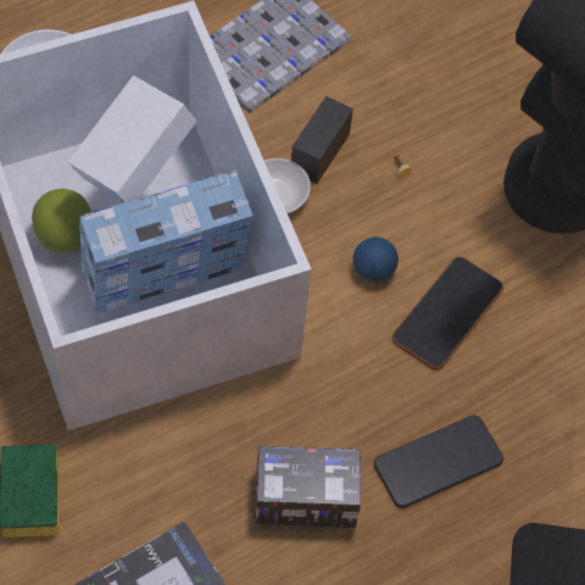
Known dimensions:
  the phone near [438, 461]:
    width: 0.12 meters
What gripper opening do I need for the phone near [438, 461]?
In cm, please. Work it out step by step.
Real size: about 12.0 cm (your figure)
There's nothing to calculate: the width is 12.0 cm.
